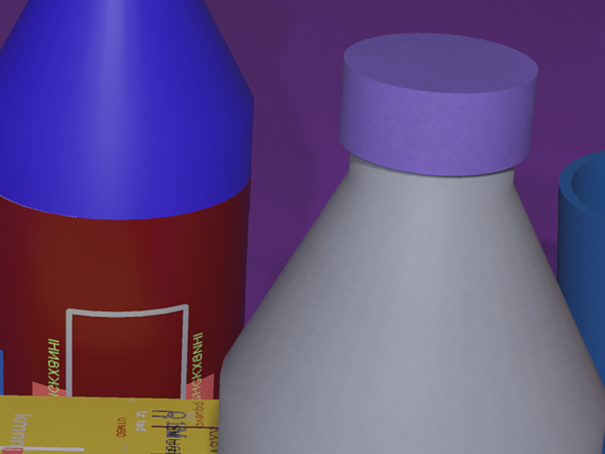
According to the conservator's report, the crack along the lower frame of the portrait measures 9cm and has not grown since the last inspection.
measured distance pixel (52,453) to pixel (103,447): 1cm
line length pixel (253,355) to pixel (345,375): 2cm
